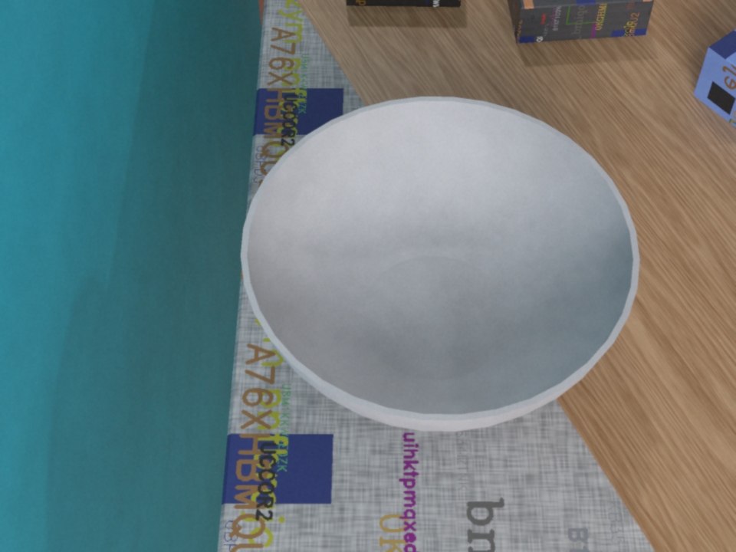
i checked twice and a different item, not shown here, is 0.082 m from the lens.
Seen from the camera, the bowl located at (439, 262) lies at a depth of 0.631 m.
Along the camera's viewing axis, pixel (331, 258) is 0.62 m out.
